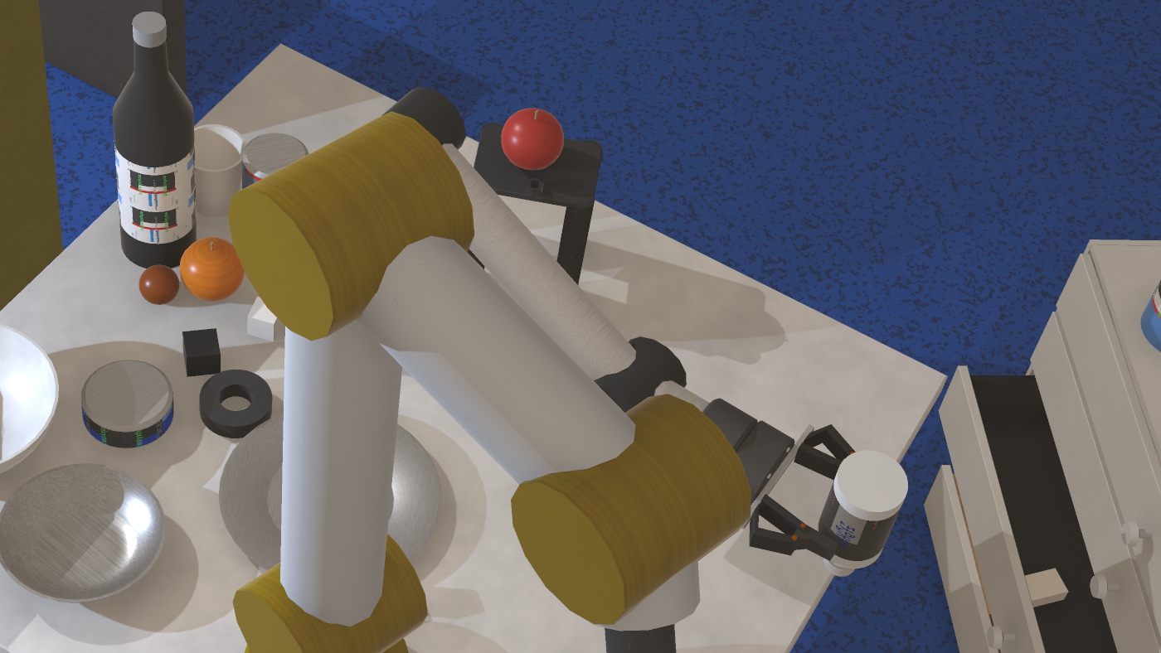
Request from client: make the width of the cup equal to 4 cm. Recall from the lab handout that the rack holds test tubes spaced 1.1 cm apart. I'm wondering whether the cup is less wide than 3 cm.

no

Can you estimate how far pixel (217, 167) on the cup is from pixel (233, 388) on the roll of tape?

28 cm

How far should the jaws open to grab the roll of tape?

7 cm

